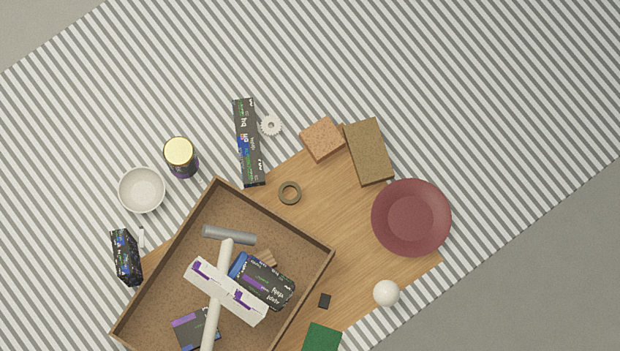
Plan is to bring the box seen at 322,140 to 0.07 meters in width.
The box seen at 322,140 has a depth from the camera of 2.58 meters.
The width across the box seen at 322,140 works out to 0.08 meters.
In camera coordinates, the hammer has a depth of 2.44 meters.
